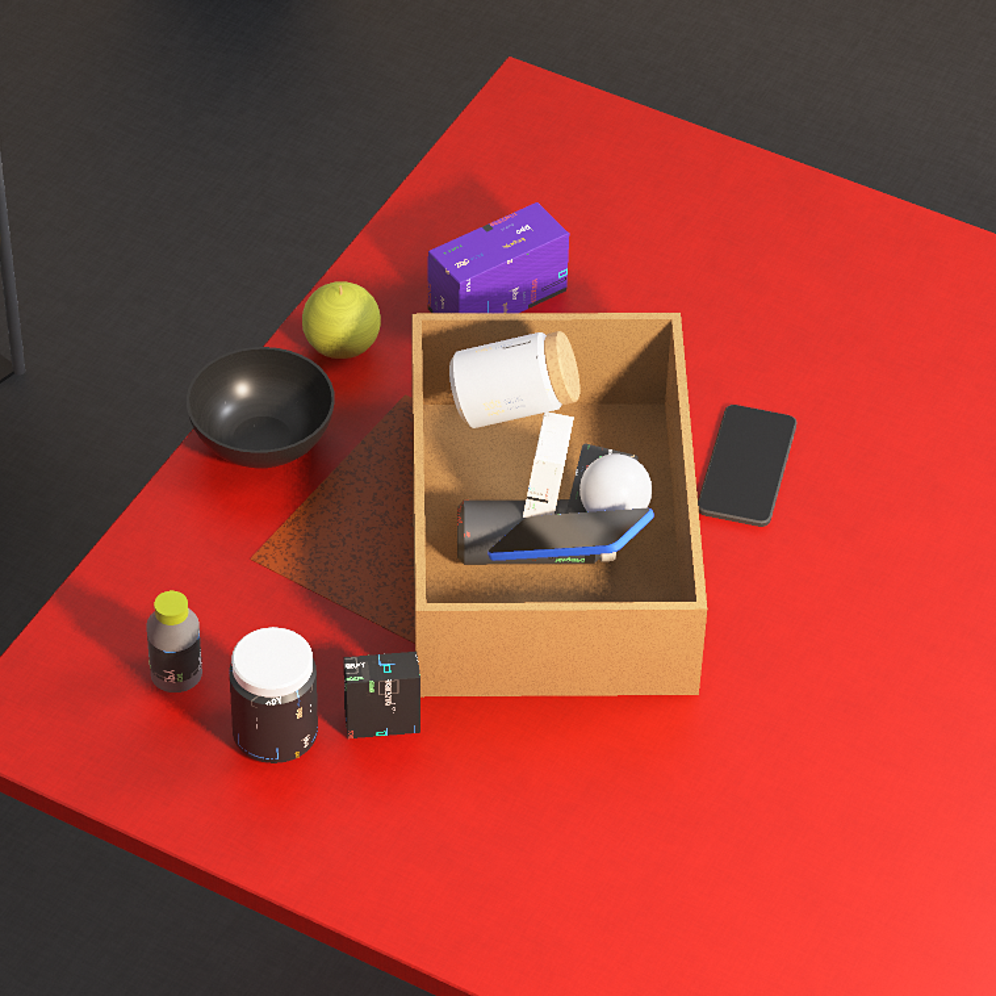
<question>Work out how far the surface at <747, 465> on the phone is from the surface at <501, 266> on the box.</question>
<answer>~0.32 metres</answer>
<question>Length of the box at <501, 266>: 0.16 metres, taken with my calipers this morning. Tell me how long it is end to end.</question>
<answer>No need to estimate: it's 0.16 metres.</answer>
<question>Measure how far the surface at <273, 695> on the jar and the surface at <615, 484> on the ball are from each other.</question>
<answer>0.39 metres</answer>
